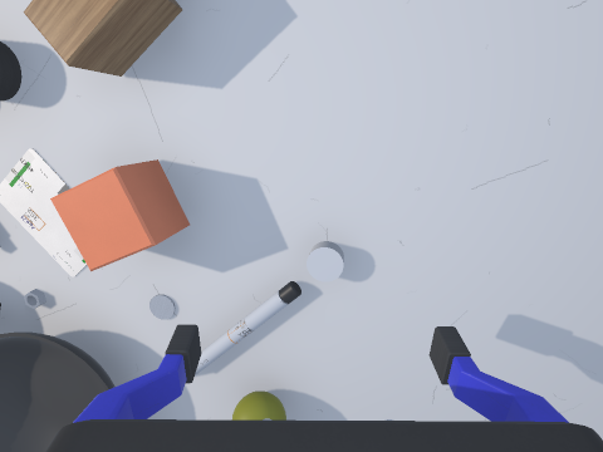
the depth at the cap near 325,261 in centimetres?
24.2 centimeters
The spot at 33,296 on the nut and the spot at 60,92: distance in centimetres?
16.4 centimeters
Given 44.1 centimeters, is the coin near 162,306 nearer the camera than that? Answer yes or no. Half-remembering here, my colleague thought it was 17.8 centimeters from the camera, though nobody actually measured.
yes
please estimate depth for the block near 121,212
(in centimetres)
21.5 centimeters
